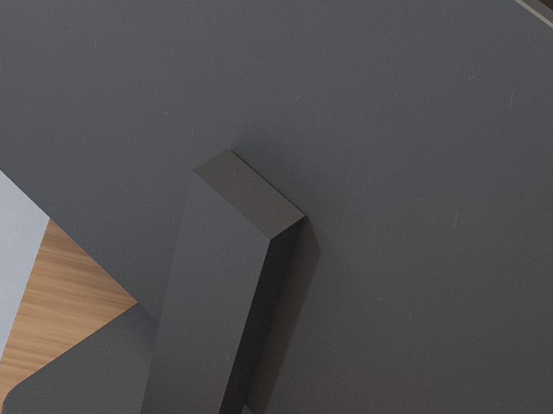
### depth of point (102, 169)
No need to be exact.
roughly 0.78 m

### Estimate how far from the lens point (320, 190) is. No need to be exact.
roughly 0.64 m

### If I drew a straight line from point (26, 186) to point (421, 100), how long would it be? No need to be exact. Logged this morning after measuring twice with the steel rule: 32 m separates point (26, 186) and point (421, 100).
I think there's been a mix-up: it looks like 0.37 m, not 32 m.

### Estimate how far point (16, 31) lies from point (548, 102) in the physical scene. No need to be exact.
roughly 0.37 m

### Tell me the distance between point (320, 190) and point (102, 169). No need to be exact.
roughly 0.18 m

